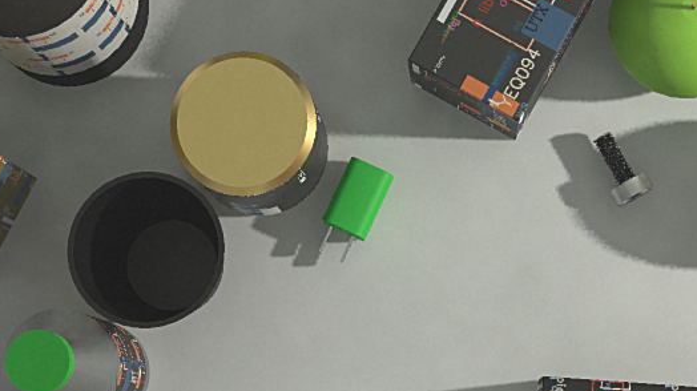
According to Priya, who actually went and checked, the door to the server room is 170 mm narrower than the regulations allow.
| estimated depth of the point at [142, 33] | 1270 mm |
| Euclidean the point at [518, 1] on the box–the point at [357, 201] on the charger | 142 mm |
